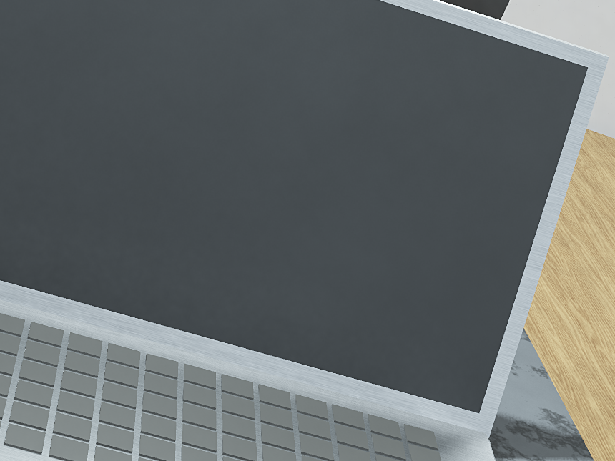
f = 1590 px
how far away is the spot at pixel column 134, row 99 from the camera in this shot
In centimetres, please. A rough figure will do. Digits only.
77
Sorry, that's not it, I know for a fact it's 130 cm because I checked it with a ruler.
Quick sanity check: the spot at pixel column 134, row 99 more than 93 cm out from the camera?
yes
